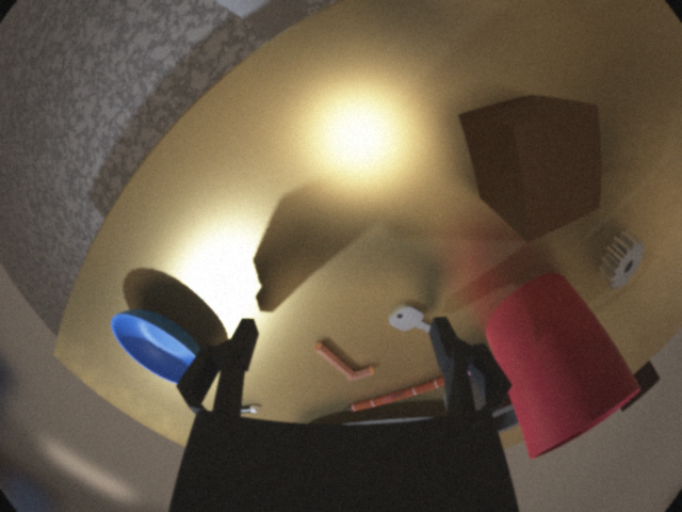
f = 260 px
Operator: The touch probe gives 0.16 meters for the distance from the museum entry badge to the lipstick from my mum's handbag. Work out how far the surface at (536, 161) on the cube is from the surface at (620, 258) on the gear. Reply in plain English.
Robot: Approximately 0.158 meters.
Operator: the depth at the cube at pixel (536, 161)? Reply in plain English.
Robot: Close to 0.06 meters.
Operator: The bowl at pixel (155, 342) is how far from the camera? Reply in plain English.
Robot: Approximately 0.185 meters.
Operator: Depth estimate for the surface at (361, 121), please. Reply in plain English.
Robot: Somewhere near 0.095 meters.
